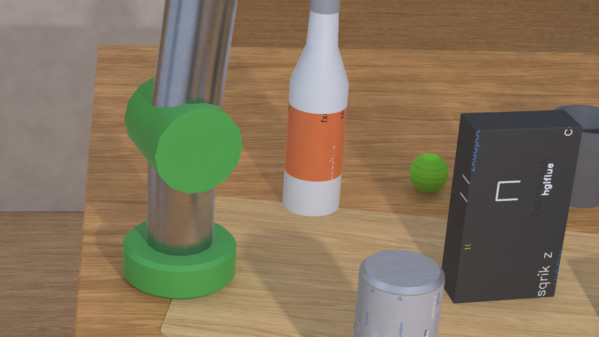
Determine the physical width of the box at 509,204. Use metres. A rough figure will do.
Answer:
0.11 m
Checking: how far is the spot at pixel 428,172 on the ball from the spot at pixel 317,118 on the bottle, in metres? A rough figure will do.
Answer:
0.16 m
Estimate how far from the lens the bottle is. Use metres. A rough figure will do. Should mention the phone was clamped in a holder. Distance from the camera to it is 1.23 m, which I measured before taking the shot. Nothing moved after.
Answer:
1.23 m
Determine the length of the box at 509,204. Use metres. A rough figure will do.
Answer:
0.18 m
